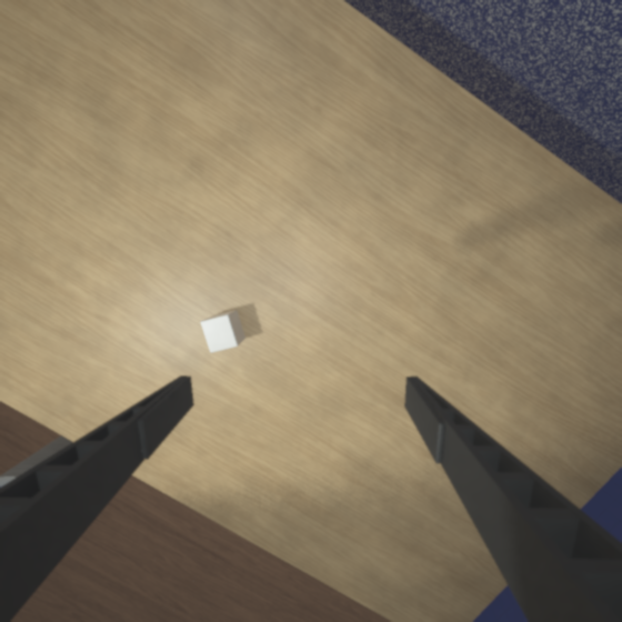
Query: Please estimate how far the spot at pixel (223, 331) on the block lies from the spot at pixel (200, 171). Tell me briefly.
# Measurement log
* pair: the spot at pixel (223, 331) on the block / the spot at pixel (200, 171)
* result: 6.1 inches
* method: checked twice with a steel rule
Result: I get 6.1 inches.
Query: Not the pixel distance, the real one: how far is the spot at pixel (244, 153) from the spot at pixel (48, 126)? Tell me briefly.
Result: 7.4 inches
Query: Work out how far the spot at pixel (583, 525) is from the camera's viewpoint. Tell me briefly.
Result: That's 1.7 inches.
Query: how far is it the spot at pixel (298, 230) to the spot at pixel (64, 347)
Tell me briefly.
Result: 11 inches
